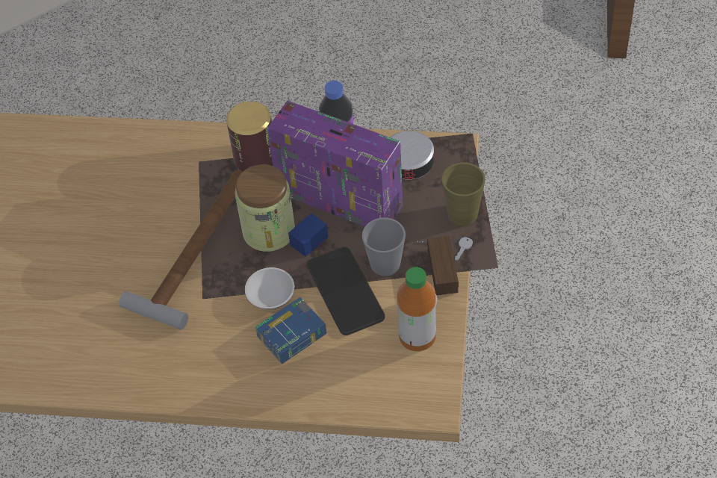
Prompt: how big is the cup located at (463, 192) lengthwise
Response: 0.1m

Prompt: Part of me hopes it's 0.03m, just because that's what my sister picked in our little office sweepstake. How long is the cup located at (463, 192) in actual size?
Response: 0.1m

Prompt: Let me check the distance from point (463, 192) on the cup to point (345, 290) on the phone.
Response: 0.26m

